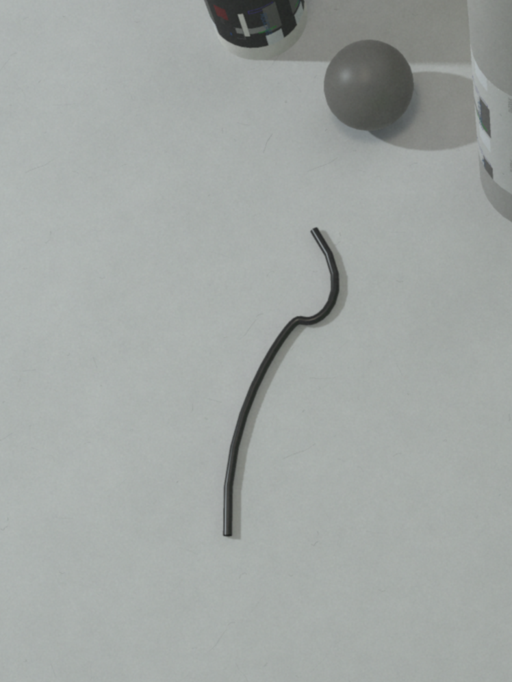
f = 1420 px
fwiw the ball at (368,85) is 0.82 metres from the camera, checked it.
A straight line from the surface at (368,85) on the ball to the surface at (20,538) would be 0.329 metres long.
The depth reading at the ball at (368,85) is 0.82 metres.
